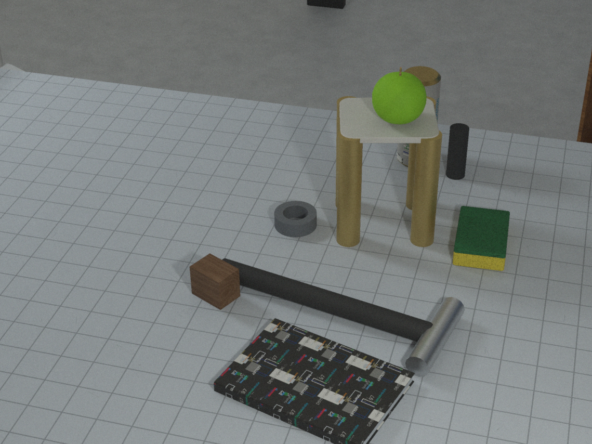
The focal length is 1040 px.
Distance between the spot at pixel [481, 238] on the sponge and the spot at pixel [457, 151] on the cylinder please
~172mm
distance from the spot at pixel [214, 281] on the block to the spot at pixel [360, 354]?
~188mm
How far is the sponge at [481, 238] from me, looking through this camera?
~1263mm
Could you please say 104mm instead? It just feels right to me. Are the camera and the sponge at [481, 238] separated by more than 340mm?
yep
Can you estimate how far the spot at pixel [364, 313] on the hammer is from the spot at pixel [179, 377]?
~216mm
